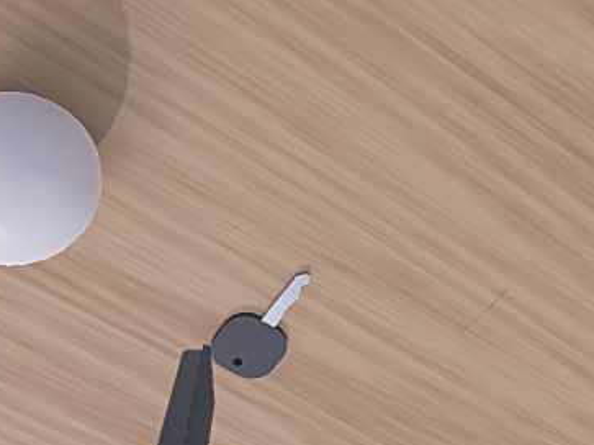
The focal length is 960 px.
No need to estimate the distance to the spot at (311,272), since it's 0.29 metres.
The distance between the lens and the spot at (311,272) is 0.29 metres.
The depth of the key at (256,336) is 0.3 metres.
